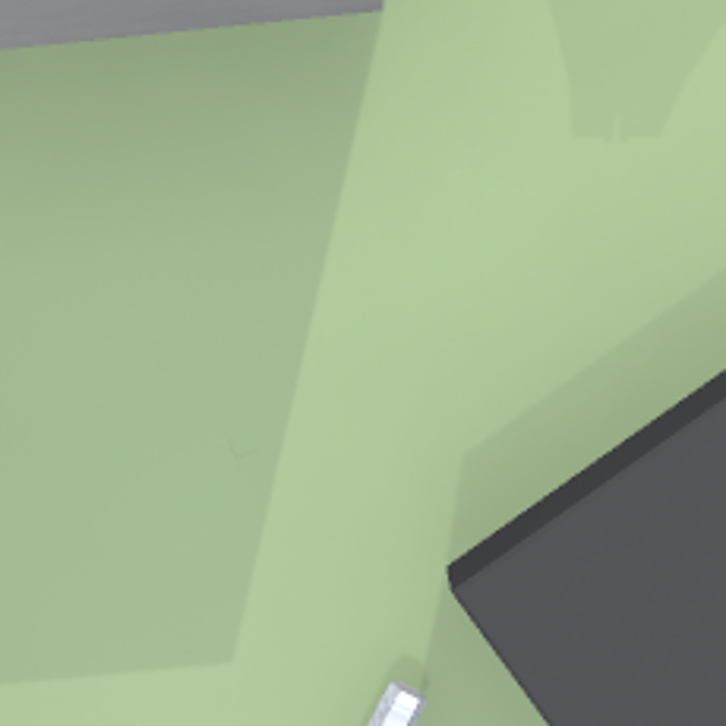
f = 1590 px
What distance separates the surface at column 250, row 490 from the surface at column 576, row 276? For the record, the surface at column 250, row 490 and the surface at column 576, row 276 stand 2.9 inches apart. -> 2.9 inches
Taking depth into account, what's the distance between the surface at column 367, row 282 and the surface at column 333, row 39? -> 1.8 inches
